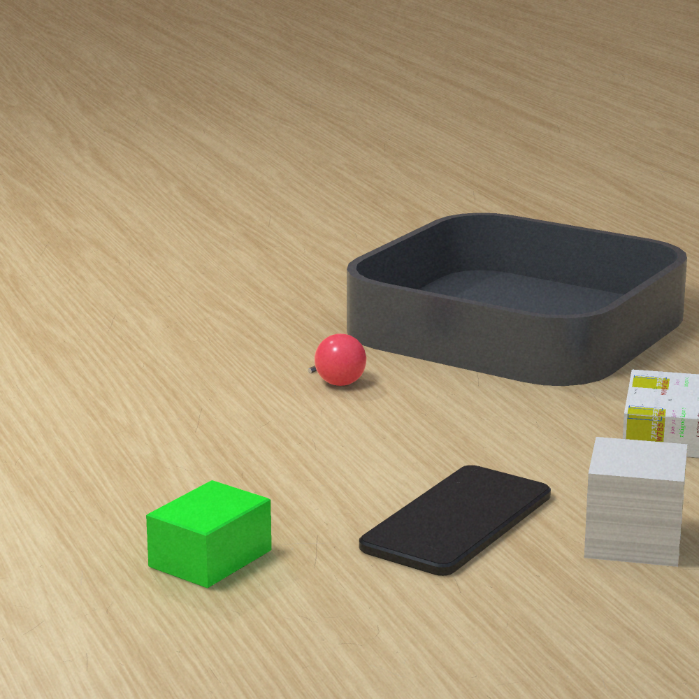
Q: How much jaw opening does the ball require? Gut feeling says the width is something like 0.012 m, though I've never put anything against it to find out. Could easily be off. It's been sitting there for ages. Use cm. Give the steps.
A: Depth ≈ 136.3 cm
Endpoints: (314, 359), (365, 359)
Size in the image = 365 - 314 = 51 px
Focal length ≈ 1800 px
Real size = depth · size in the image / focal length = 136.3 · 51 / 1800 = 3.9 cm
